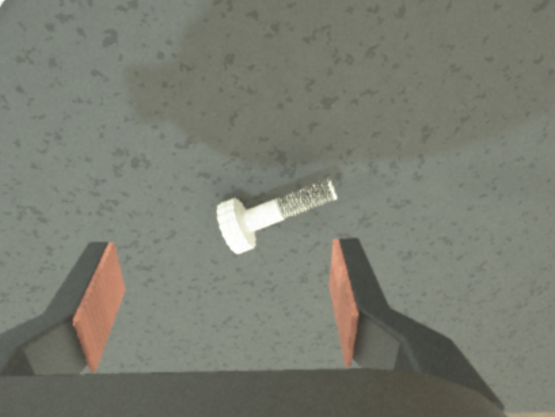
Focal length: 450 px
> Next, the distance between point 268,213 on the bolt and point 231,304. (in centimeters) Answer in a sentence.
That's roughly 9 centimetres.
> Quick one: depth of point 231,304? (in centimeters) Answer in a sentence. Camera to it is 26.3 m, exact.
About 26.3 centimetres, going by the photo. Is 26.3 m a typo?
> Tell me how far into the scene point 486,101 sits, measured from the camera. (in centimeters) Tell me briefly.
Approximately 18.9 centimetres.
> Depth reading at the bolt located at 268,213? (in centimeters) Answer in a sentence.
It's 19.6 centimetres away.
